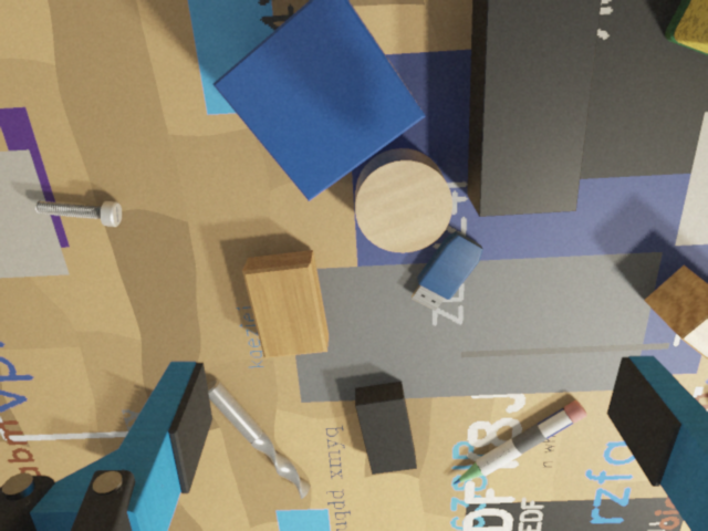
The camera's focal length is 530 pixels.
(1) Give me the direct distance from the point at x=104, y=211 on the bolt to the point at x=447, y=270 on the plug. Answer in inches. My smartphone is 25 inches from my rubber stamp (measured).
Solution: 6.3
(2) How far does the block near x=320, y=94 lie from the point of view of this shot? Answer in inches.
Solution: 7
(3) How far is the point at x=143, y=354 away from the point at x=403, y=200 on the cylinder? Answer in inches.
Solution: 6.5
